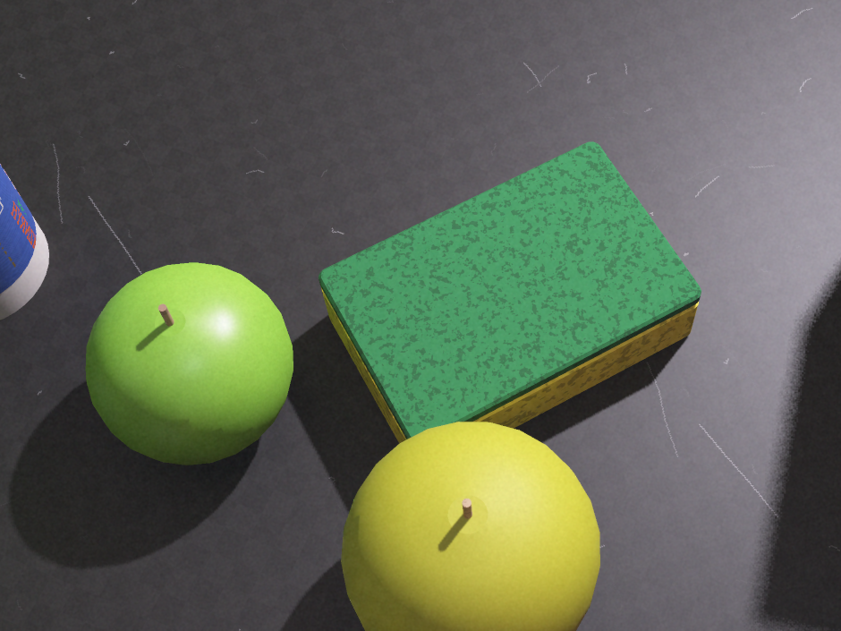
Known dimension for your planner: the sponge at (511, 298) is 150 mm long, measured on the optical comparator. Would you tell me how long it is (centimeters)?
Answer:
15 centimetres.
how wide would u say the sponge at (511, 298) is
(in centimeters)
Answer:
Roughly 10.2 centimetres.
